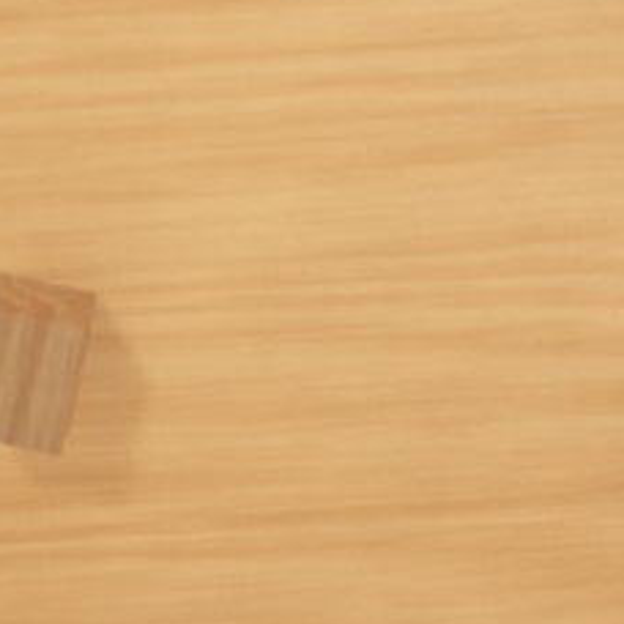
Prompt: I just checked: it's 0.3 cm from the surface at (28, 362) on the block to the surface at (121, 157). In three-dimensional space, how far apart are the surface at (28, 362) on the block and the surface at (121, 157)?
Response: Roughly 6.9 cm. The 0.3 cm figure must have the wrong number or unit.

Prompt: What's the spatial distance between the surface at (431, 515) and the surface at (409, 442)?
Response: approximately 3.3 cm

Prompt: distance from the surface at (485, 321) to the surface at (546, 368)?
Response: approximately 2.7 cm

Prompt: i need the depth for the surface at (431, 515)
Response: approximately 40.8 cm

